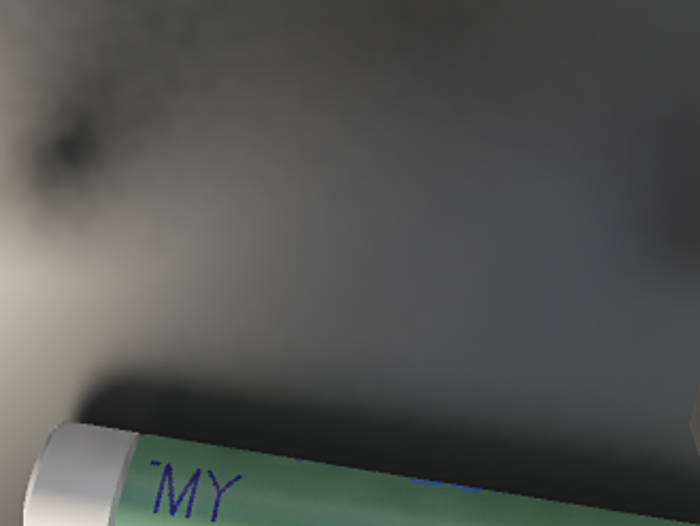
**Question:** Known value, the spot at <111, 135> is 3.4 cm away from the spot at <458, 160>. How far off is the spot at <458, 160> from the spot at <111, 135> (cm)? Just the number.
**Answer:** 3.4

